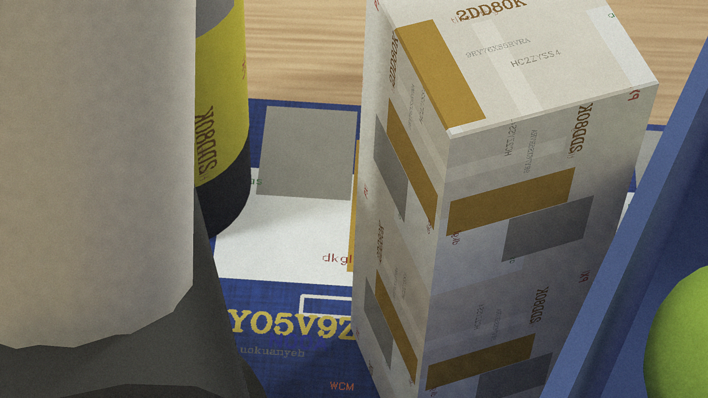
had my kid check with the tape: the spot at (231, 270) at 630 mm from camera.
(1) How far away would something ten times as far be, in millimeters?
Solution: 6300 mm
